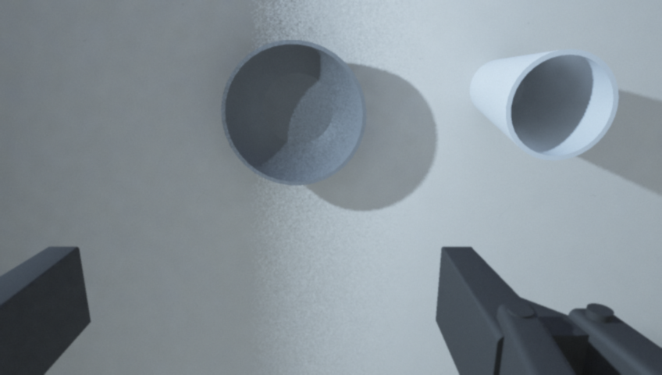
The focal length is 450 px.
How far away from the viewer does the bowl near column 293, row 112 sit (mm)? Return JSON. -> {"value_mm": 375}
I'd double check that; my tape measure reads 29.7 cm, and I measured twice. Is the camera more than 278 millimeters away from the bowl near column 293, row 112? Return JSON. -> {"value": true}
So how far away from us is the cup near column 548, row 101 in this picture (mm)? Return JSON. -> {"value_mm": 261}
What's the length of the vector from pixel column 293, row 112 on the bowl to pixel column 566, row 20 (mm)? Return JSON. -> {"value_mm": 180}
